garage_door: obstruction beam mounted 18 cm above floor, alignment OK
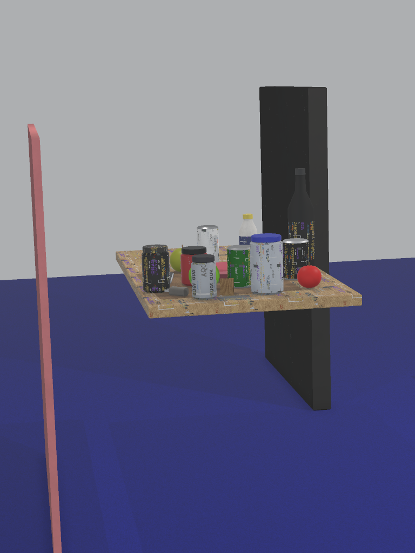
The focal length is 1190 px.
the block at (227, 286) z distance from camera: 313 cm
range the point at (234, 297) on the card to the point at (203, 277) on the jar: 10 cm
